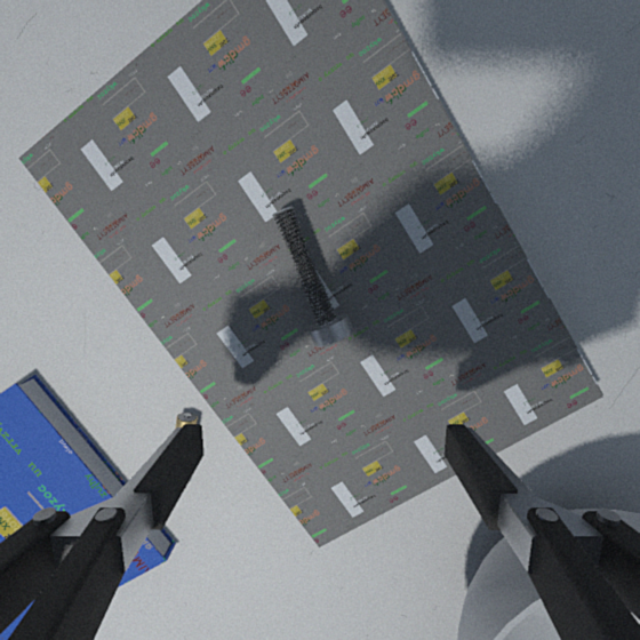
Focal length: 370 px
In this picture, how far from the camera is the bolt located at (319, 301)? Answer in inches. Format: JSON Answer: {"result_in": 6.2}
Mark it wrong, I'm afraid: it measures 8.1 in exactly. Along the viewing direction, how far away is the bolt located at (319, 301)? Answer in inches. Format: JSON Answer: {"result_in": 8.1}
